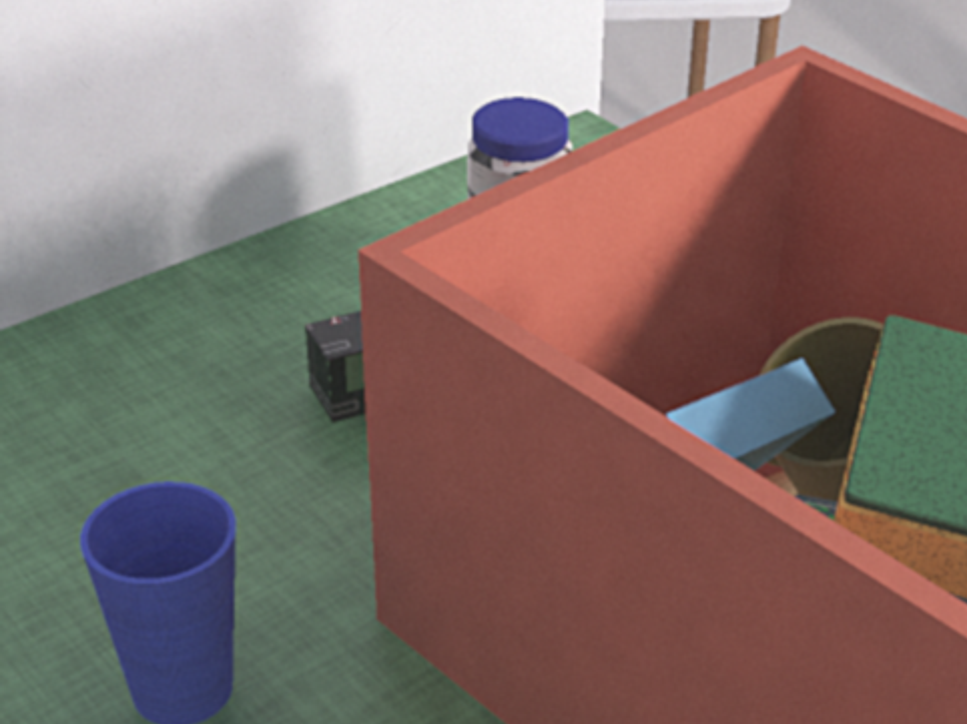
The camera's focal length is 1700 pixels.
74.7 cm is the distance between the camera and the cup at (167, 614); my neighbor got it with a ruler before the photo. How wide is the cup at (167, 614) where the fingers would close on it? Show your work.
Distance = 74.7 cm (as stated)
Endpoints: (99, 603), (233, 603)
Apparent size = 233 - 99 = 134 px
Real size = distance · apparent size / focal length = 74.7 · 134 / 1700 = 5.9 cm
